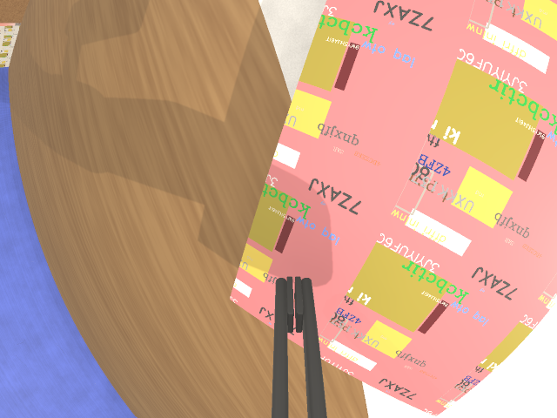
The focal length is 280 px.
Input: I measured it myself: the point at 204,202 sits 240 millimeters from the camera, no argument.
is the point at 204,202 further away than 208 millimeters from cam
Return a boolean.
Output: True
